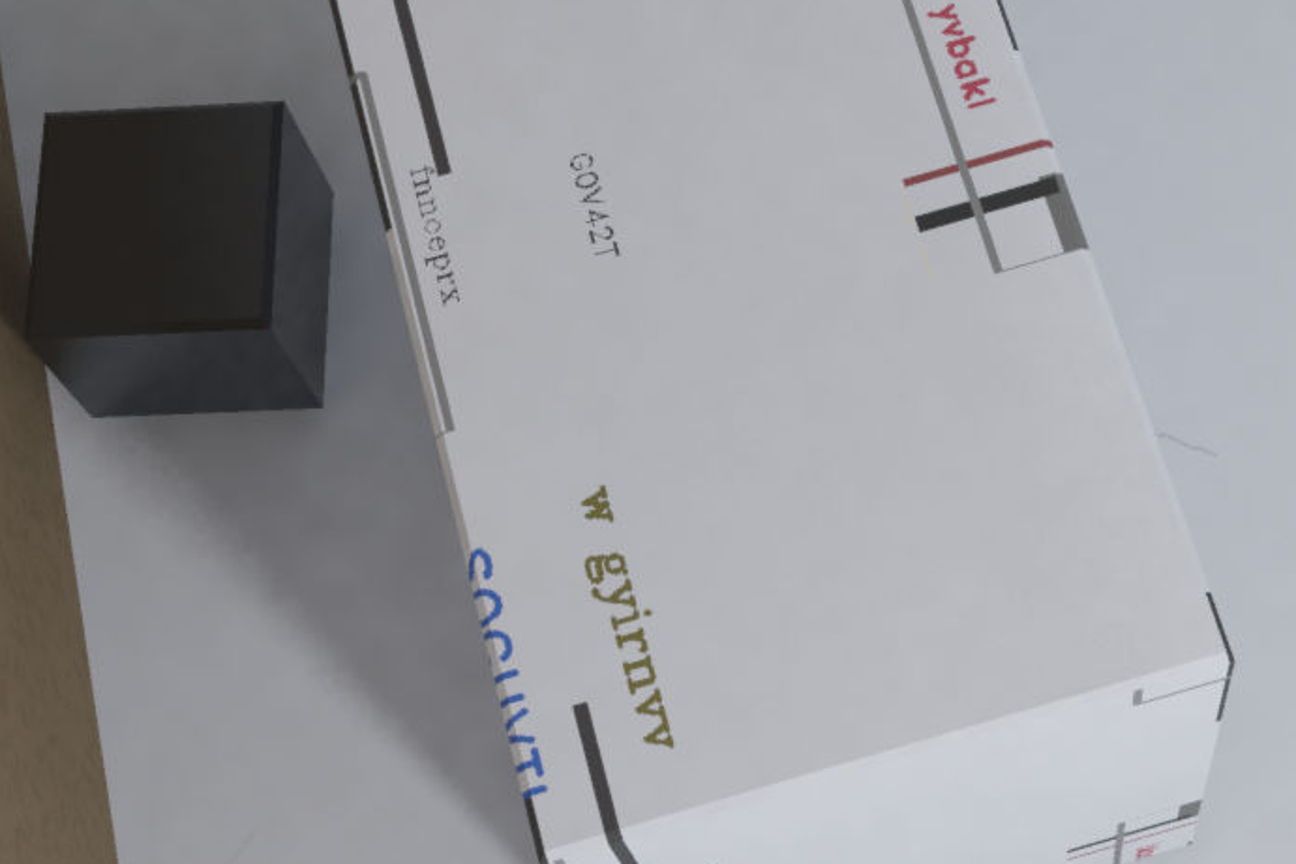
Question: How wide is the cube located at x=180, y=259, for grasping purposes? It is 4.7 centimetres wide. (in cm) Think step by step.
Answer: Real span ≈ 4.7 cm (your figure)
There's nothing to calculate: the width is 4.7 cm.
